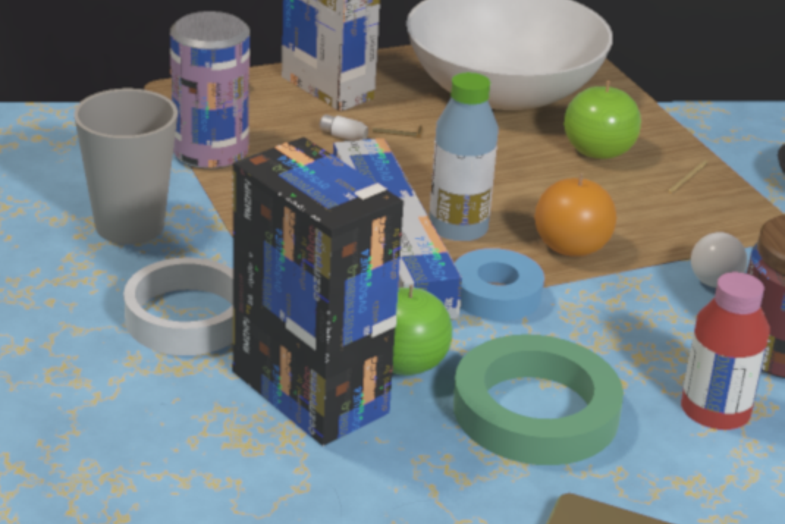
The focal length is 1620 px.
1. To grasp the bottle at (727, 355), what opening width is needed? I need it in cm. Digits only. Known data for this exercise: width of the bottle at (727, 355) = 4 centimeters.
4
